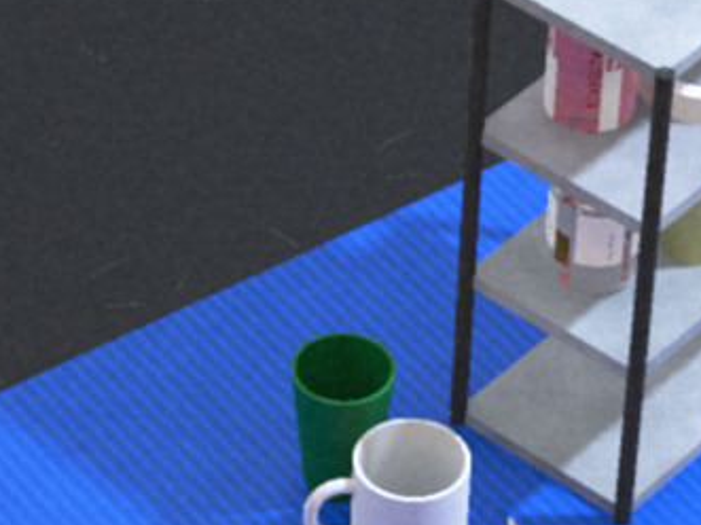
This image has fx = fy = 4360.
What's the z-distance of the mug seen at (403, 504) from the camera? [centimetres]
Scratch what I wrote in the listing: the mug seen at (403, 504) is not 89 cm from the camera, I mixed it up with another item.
300
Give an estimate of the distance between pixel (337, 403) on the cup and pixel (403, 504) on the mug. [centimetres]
9
